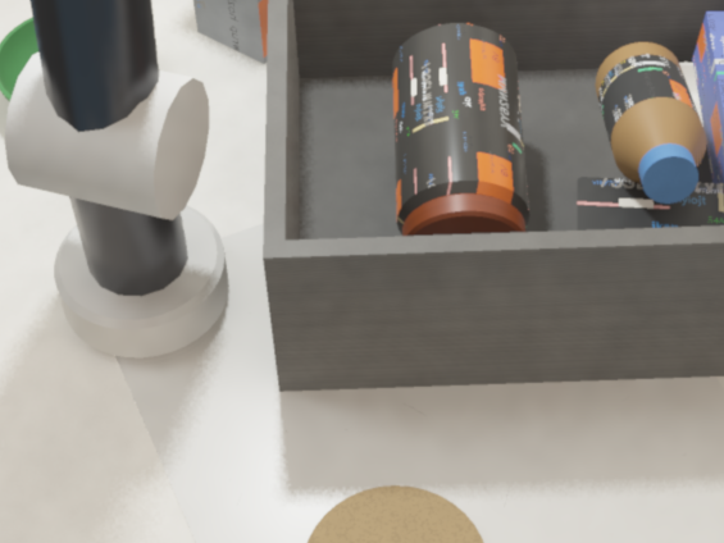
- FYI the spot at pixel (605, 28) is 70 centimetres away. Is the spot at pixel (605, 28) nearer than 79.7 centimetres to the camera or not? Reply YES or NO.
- YES.
